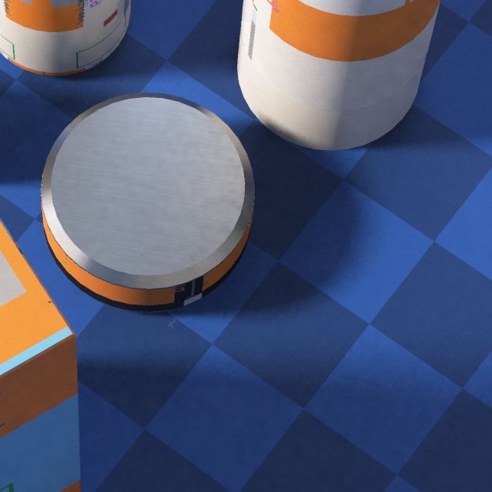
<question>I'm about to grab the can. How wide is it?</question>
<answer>84 mm</answer>
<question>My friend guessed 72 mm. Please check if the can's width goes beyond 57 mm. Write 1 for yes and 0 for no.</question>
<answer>1</answer>
